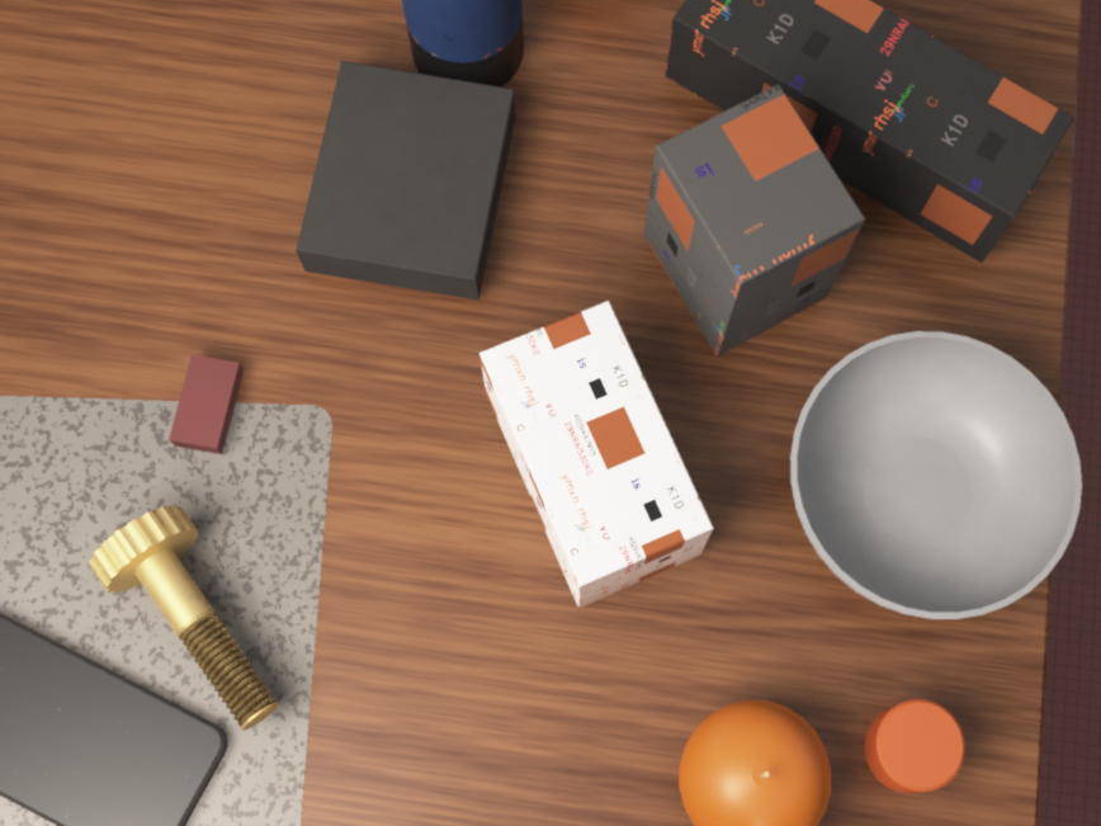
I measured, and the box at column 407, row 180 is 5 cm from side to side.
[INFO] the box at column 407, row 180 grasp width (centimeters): 5
